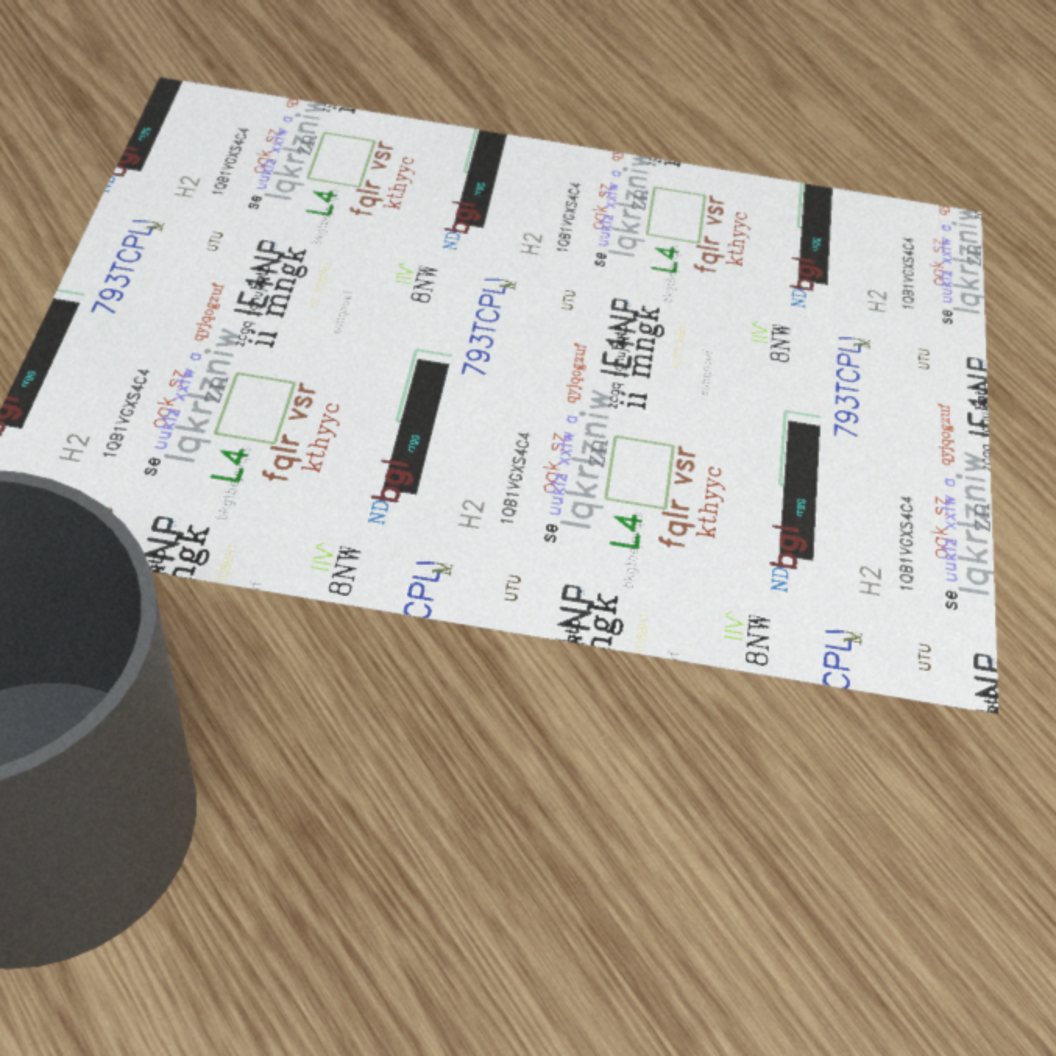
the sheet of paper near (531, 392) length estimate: 12 inches
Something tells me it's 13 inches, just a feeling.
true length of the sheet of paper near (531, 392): 12 inches
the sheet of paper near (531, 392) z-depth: 19 inches
